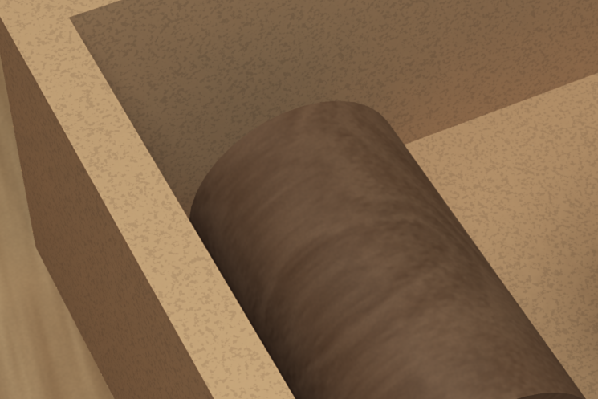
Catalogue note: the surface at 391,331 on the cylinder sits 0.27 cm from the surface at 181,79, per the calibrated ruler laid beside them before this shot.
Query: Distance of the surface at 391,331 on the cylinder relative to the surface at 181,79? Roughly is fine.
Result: About 8 cm, going by the photo. Is 0.27 cm a typo?
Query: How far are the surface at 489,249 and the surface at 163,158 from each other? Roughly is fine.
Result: I get 7 cm.
